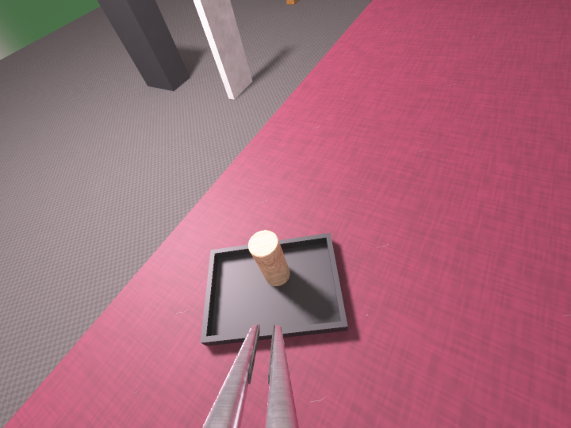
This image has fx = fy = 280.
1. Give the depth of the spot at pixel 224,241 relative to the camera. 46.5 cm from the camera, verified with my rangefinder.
46.5 cm
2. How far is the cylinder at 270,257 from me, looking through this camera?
33.5 cm
